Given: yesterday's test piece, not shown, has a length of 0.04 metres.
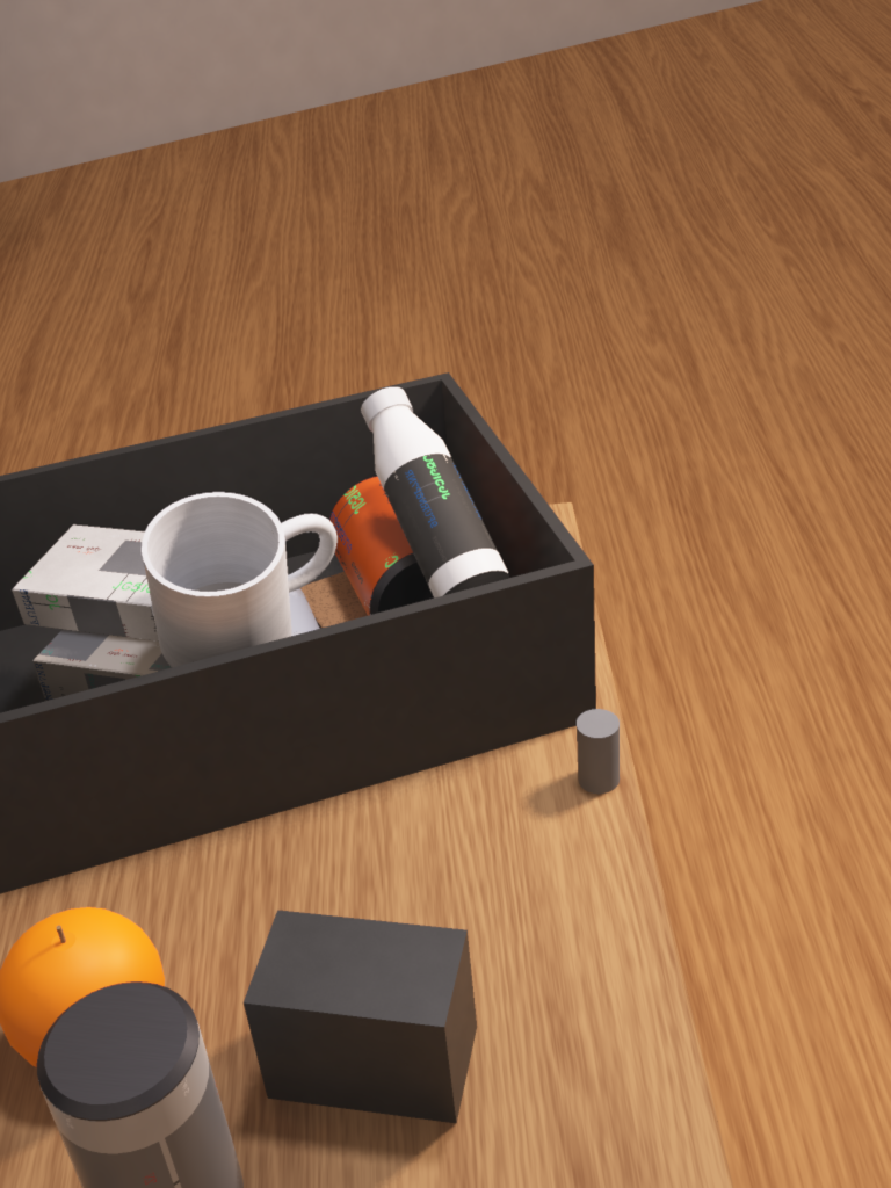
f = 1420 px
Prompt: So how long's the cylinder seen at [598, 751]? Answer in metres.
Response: 0.05 m.

